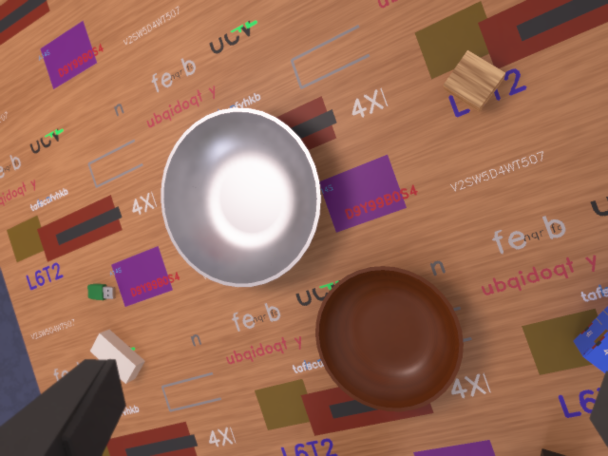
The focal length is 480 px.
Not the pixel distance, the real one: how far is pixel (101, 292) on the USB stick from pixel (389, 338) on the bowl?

About 29.6 centimeters.

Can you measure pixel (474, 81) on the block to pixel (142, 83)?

About 30.7 centimeters.

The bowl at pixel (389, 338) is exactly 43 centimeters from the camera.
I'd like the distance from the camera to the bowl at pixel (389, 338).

43 centimeters.

